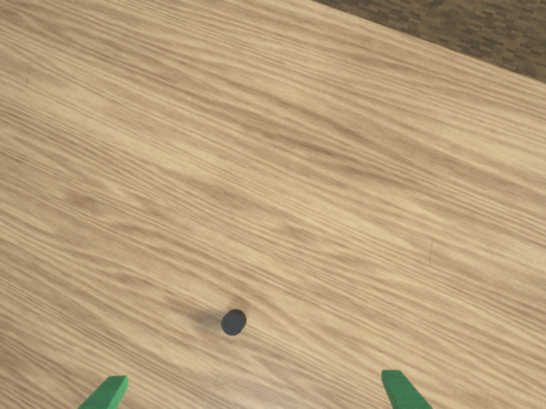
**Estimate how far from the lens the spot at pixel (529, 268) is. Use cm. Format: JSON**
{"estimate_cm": 21.9}

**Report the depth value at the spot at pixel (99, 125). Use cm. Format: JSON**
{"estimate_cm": 26.1}

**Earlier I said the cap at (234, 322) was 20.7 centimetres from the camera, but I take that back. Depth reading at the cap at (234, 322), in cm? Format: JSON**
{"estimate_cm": 22.3}

